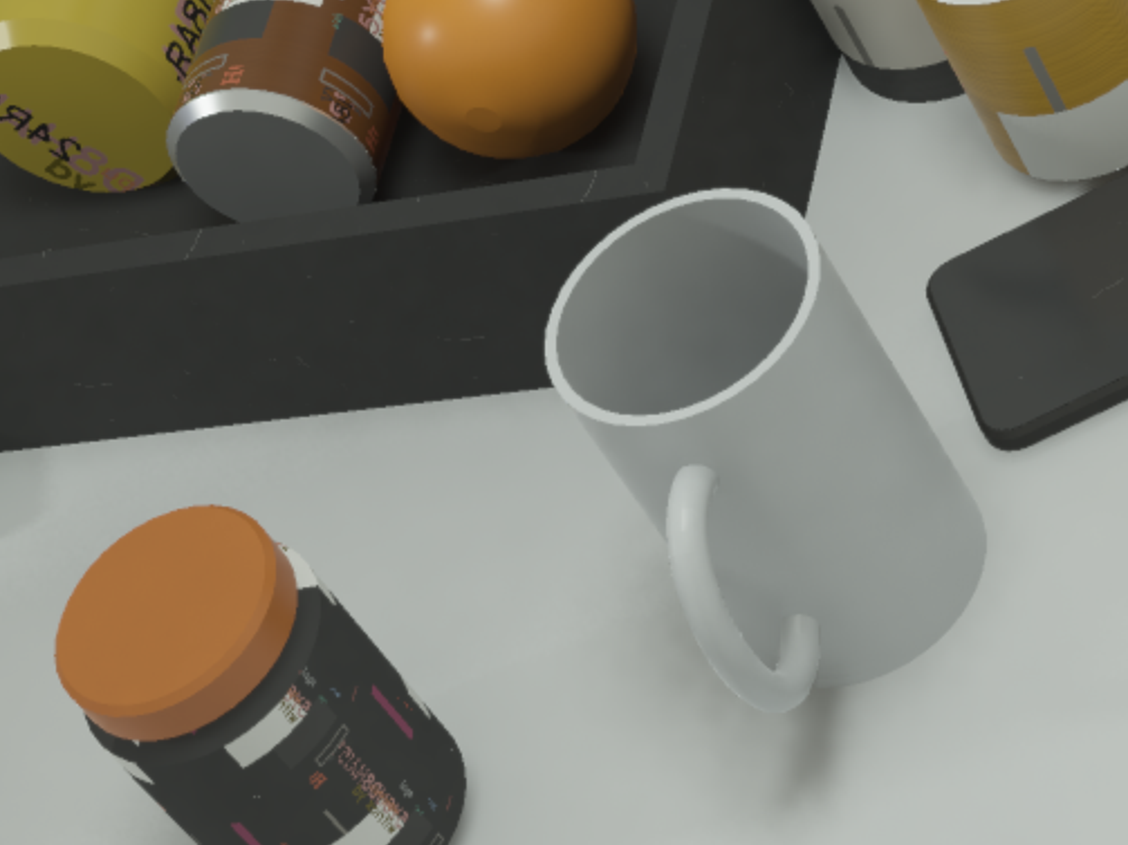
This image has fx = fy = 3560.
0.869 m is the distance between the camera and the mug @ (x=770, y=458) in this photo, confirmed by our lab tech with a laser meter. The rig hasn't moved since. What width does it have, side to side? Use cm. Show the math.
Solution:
Distance from the camera ~ 86.9 cm (from the question)
Endpoints: (644, 510), (895, 370)
Span in the image = sqrt((895 - 644)**2 + (510 - 370)**2) = 287 px
Physical span = distance from the camera * span in the image / focal length = 86.9 * 287 / 3560 = 7.0 cm
